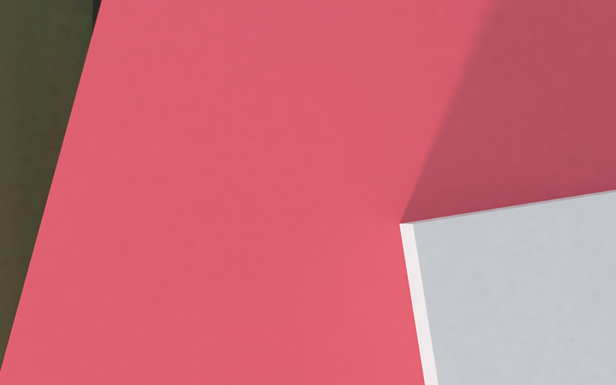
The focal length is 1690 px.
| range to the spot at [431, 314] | 0.313 meters |
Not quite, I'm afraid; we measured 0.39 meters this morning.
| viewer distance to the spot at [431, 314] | 0.39 meters |
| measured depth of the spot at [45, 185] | 0.918 meters |
